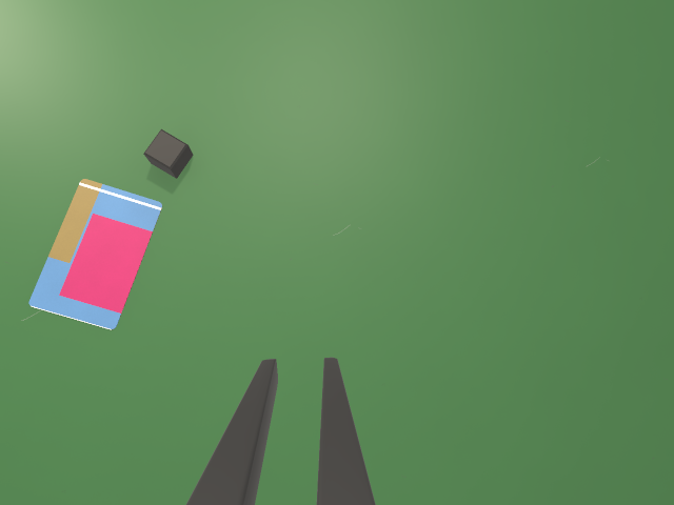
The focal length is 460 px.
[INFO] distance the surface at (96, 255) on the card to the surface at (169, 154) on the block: 3.1 inches.
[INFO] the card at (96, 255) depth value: 11.4 inches.
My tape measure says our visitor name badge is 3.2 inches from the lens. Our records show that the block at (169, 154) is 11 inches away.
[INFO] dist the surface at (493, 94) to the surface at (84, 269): 11.9 inches.
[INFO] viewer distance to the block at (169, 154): 11 inches.
